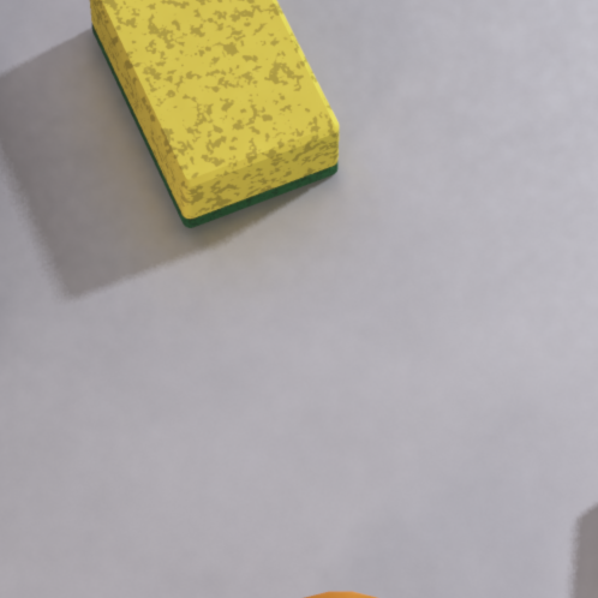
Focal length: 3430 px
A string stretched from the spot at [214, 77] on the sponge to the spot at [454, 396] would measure 5.6in.
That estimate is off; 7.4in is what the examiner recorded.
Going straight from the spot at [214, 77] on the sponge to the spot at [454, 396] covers 7.4in.
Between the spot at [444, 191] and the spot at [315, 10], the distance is 4.6in.
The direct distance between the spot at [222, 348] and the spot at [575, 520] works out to 7.2in.
